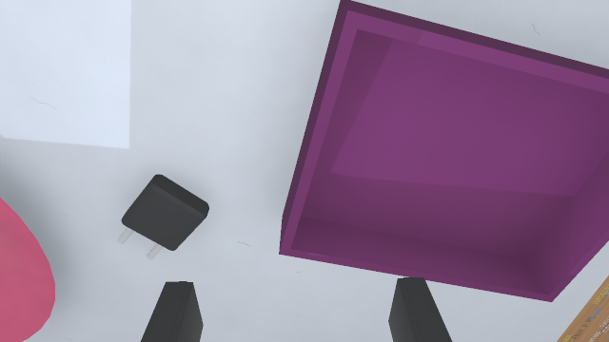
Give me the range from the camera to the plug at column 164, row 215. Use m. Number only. 0.197
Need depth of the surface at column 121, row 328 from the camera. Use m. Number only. 0.273
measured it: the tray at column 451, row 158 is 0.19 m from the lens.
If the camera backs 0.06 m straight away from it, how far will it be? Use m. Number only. 0.25
